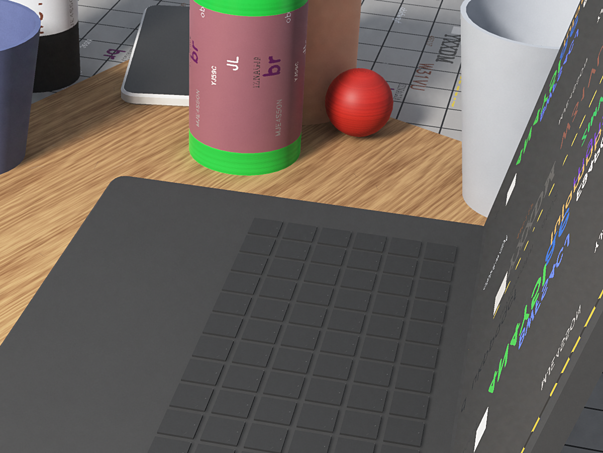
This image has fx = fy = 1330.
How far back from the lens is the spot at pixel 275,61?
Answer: Approx. 761 mm.
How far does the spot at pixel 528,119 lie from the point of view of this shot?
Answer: Approx. 717 mm.
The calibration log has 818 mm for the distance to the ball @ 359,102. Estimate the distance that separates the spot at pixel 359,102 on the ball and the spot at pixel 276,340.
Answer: Approx. 232 mm.
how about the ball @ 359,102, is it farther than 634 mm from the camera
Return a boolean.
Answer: True
